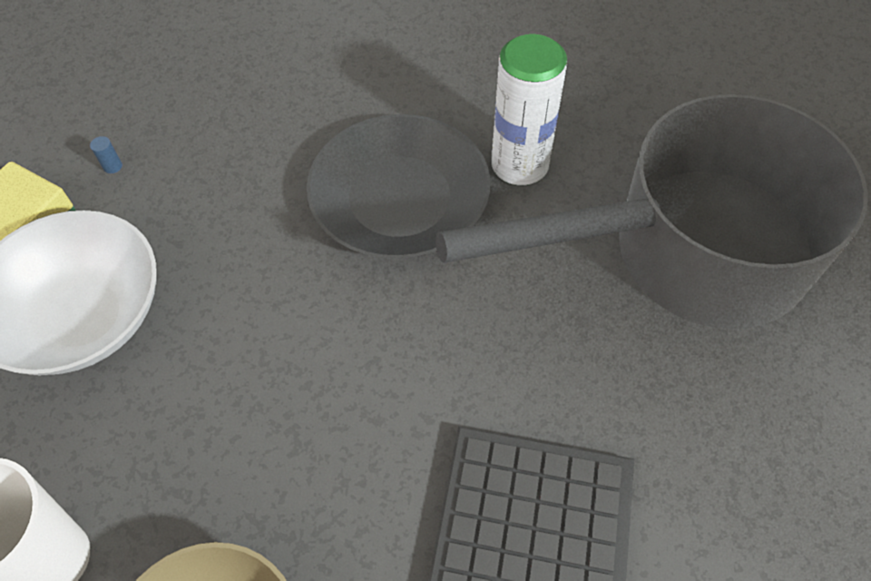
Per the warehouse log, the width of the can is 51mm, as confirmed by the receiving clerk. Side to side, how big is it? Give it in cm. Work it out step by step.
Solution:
Real size = 5.1 cm (your figure)
So the width is 5.1 cm.
